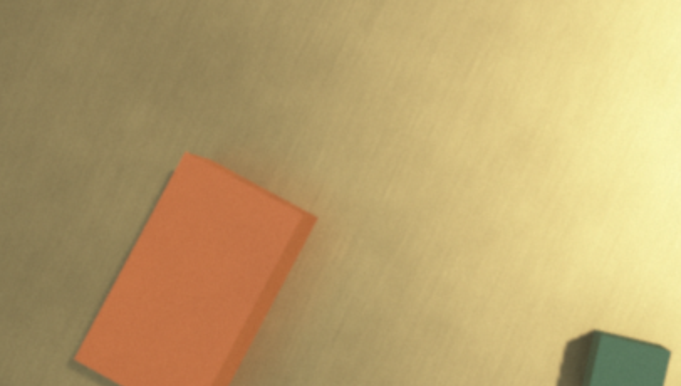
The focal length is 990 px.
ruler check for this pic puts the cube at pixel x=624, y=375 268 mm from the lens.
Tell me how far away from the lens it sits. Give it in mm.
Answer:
268 mm
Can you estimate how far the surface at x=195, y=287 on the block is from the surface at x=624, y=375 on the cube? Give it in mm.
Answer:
123 mm
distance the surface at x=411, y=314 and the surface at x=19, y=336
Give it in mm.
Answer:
121 mm
